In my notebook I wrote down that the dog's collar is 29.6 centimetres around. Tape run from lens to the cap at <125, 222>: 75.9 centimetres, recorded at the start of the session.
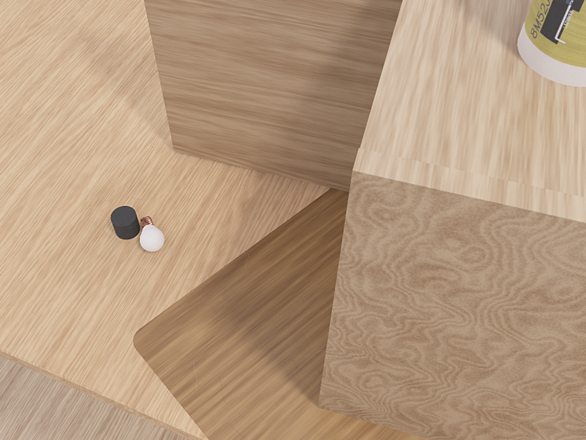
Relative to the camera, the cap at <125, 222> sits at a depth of 75.9 centimetres.
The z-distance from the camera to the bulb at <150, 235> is 75 centimetres.
